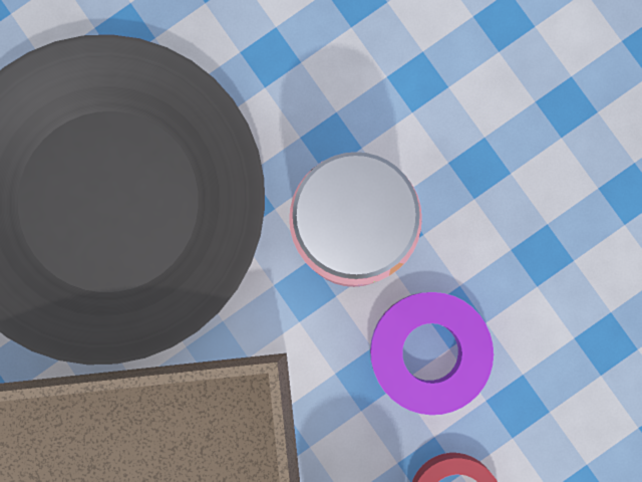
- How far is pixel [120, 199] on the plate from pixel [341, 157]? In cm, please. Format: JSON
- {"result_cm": 16.5}
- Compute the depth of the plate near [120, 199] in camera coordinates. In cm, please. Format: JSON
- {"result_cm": 52.5}
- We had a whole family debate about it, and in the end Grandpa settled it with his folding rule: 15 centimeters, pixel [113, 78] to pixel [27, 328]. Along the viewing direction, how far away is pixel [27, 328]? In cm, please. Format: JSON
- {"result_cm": 52.3}
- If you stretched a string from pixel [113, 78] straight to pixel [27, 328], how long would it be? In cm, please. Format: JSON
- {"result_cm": 15}
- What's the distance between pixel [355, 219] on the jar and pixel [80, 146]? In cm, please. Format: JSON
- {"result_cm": 20}
